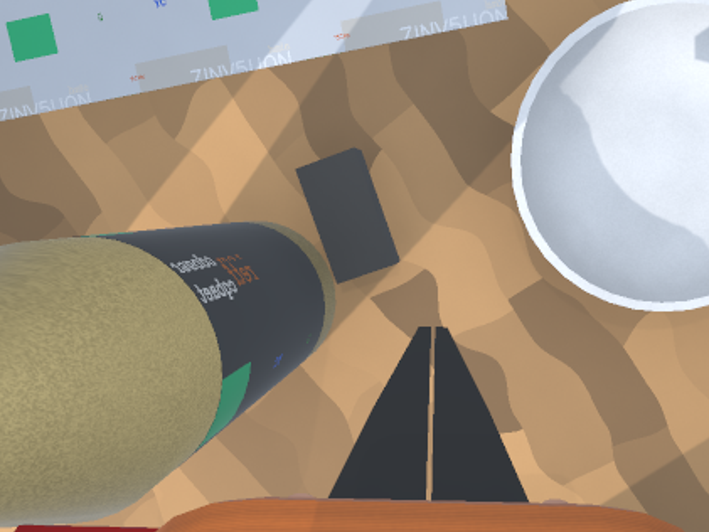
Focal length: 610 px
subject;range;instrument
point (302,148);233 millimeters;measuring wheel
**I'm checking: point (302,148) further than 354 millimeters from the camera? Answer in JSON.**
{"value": false}

